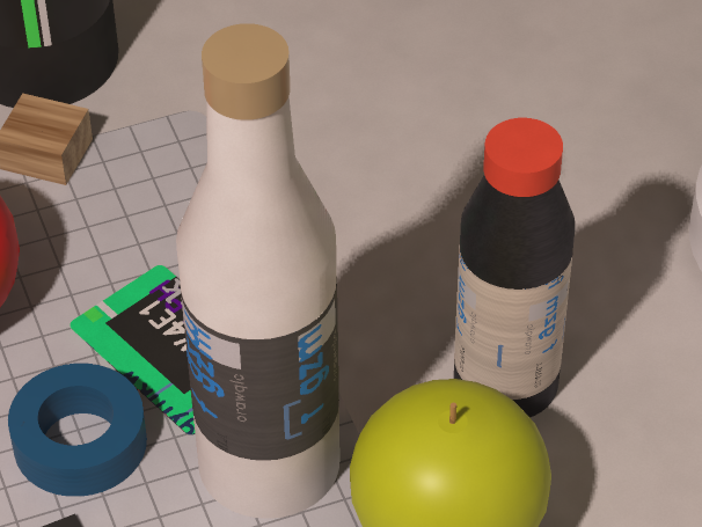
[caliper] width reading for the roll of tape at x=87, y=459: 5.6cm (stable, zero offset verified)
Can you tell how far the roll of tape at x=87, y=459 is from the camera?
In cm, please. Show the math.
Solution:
Real size = 5.6 cm (given)
Edge pixels: (11, 439), (144, 420)
Size in pixels = sqrt((144 - 11)^2 + (439 - 420)^2) = 134 px
Focal length ≈ 2240 px
Distance from the camera = focal length * real size / size in pixels = 2240 * 5.6 / 134 = 93.6 cm
